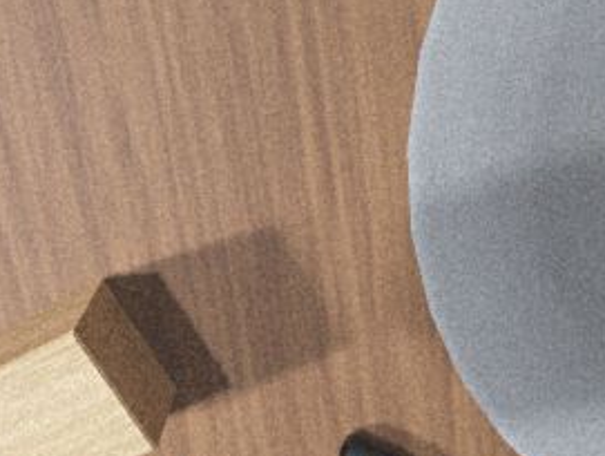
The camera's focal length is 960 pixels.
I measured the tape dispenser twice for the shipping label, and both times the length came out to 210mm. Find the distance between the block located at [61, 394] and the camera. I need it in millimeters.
201mm.
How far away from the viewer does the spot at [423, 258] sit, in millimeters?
193mm.
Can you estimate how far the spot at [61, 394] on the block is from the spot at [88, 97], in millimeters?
63mm.
